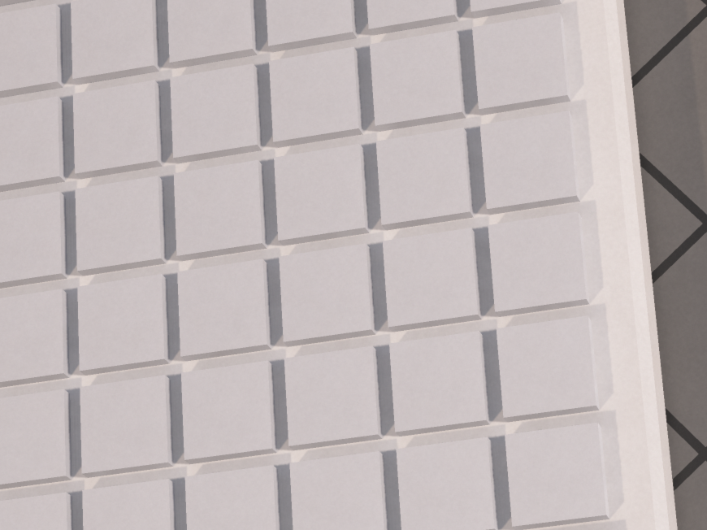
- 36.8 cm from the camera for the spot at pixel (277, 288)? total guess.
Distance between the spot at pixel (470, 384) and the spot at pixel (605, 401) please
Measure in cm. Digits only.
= 2.3
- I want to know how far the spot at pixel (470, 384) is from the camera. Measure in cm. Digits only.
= 47.7
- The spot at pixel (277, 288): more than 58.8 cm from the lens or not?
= no
